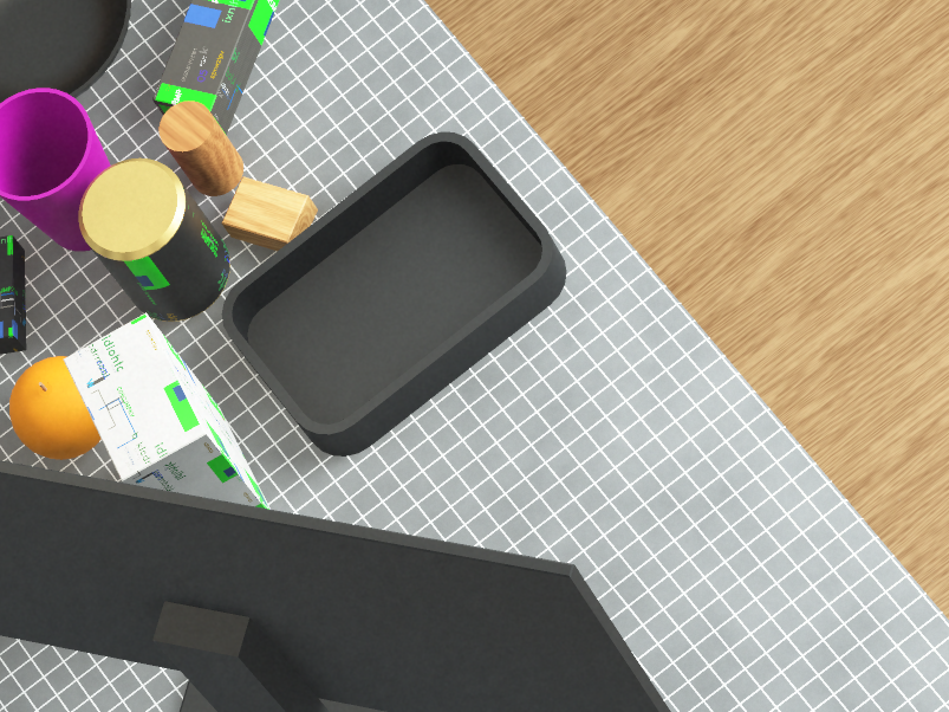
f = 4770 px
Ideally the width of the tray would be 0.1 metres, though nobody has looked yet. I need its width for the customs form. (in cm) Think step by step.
Depth: about 315.0 cm
Edges: (330, 209), (460, 375)
Size in the image = sqrt((460 - 330)^2 + (375 - 209)^2) = 211 px
Actual size = depth * size in the image / focal length = 315.0 * 211 / 4770 = 13.9 cm
